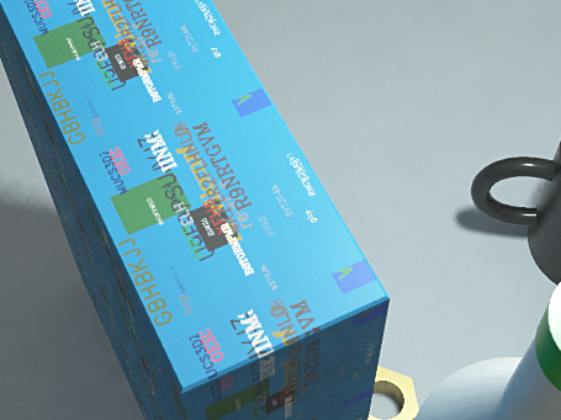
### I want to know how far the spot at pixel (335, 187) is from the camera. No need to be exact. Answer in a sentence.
It's 25 inches away.

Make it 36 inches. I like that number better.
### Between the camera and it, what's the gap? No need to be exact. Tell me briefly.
25 inches, roughly.

